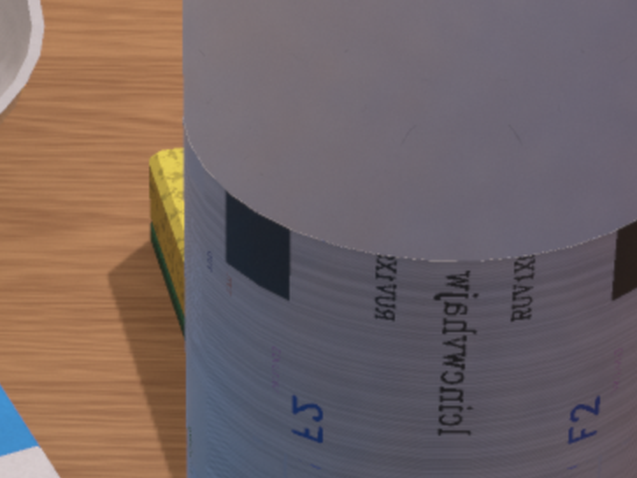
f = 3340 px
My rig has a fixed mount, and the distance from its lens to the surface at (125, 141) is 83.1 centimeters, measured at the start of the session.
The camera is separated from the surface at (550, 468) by 55.9 centimeters.
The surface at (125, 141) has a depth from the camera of 83.1 centimeters.
